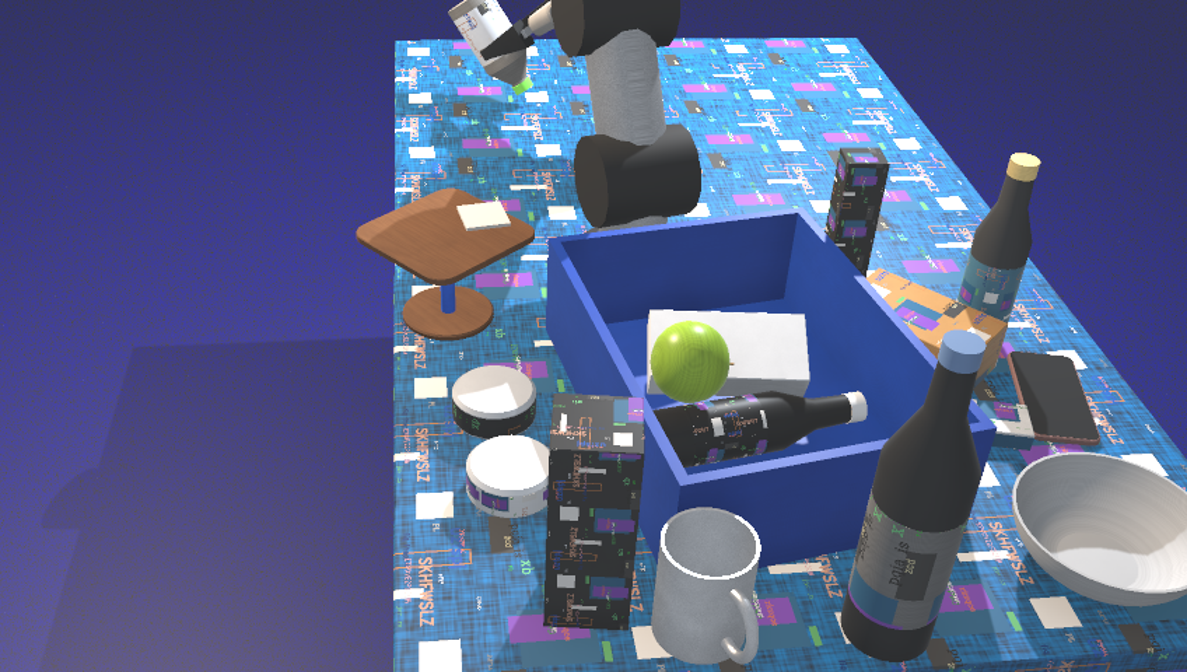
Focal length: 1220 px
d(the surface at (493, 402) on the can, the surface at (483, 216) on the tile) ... 9.5 inches
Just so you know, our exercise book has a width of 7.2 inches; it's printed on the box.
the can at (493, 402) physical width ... 3.2 inches
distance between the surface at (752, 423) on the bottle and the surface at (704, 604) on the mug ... 10 inches
